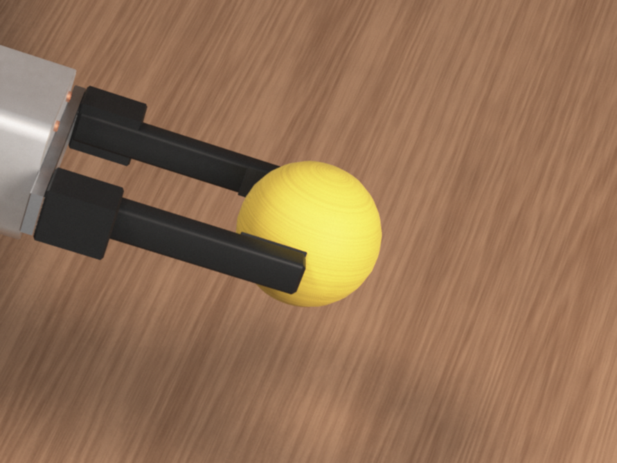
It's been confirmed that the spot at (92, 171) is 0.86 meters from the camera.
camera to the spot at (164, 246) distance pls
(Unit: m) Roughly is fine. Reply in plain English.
In camera coordinates, the spot at (164, 246) has a depth of 0.51 meters.
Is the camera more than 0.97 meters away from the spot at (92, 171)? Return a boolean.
False
